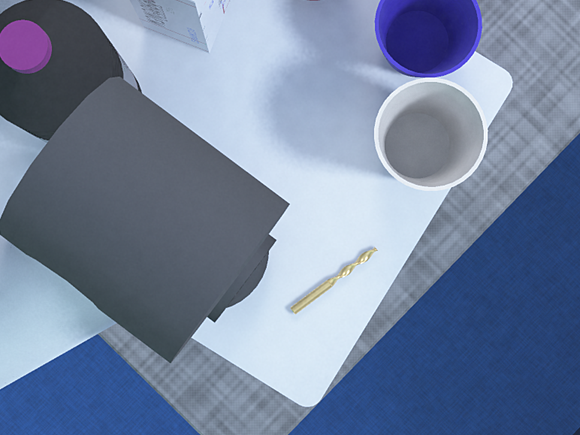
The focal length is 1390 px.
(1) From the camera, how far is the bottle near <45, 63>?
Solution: 84 centimeters
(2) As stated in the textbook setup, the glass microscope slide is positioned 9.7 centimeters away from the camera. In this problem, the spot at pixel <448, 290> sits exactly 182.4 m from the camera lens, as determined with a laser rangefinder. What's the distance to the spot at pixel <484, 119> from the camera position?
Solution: 104.1 centimeters
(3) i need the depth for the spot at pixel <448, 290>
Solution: I think there's been a mix-up: it looks like 182.4 centimeters, not 182.4 m.
